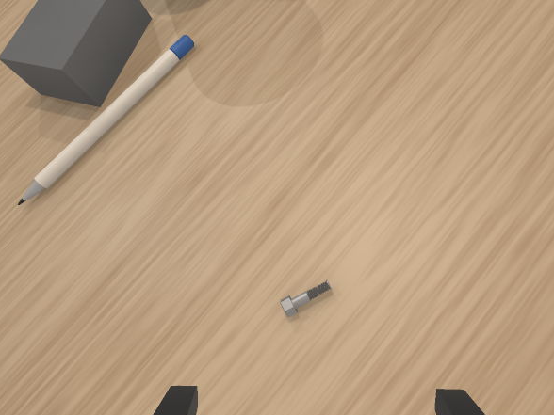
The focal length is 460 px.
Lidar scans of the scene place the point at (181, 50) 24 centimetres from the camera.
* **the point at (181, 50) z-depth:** 24 centimetres
